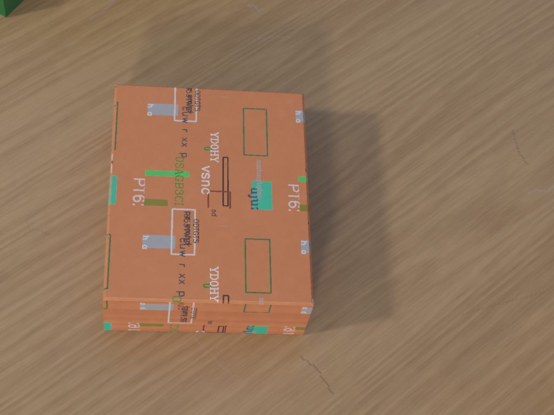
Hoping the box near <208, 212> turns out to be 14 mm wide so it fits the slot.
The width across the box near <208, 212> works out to 70 mm.
